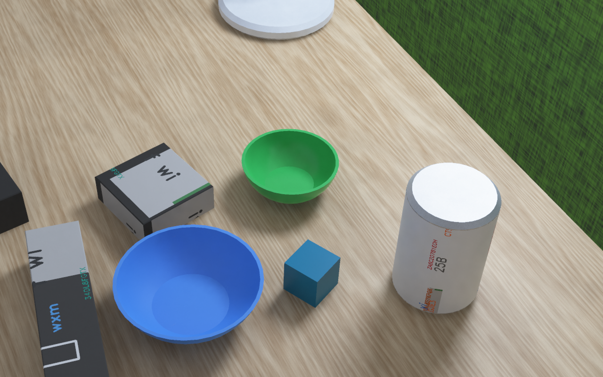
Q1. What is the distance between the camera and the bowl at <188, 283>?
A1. about 75.2 centimetres

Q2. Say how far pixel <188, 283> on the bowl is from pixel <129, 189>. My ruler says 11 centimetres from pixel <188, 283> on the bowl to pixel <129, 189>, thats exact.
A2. 11 centimetres

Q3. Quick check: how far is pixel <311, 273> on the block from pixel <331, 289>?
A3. about 3.9 centimetres

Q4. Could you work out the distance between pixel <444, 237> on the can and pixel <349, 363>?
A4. about 13 centimetres

